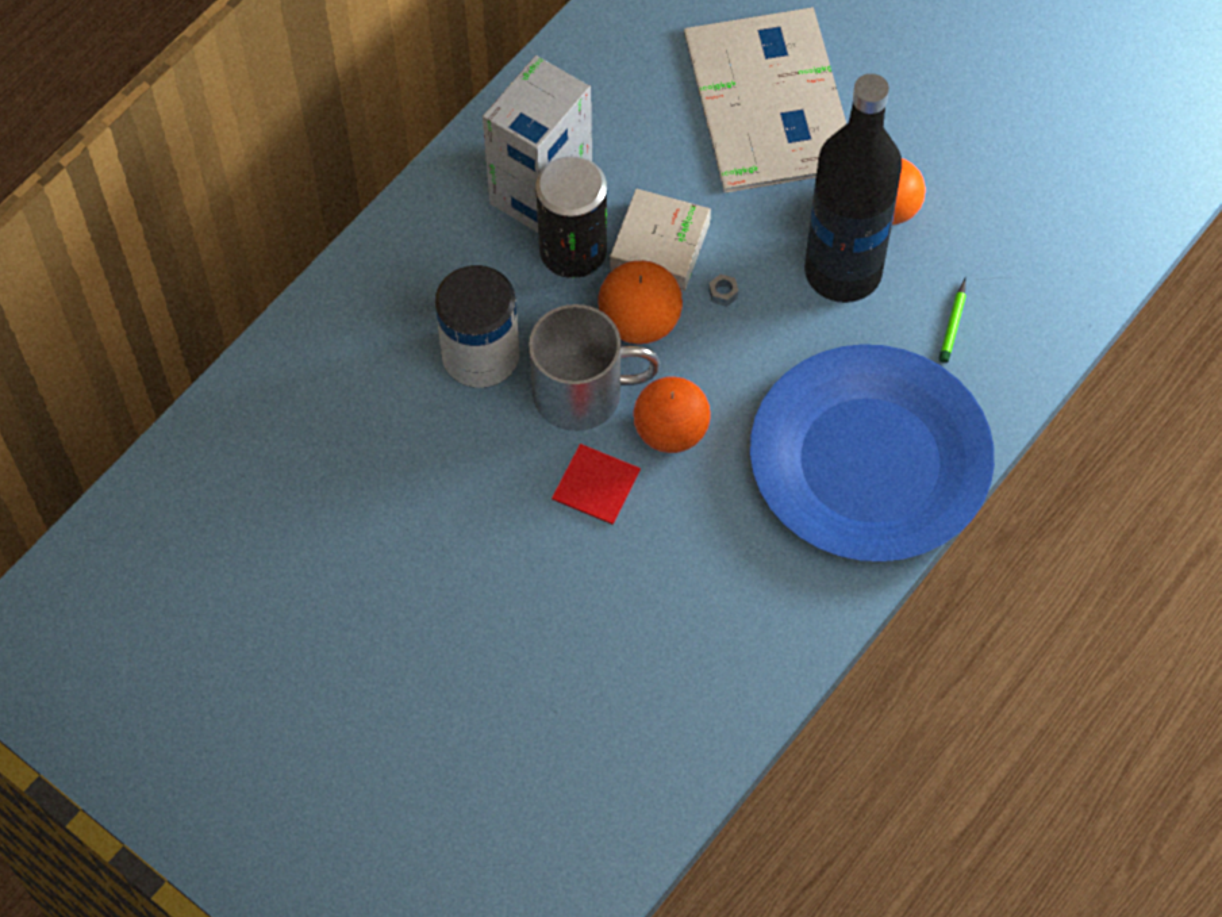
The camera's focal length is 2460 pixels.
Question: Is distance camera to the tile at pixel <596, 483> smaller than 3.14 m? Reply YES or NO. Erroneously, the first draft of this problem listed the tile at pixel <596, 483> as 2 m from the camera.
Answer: YES.

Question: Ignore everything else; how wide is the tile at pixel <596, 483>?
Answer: 0.06 m.

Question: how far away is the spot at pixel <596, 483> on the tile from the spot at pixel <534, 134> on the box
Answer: 0.33 m.

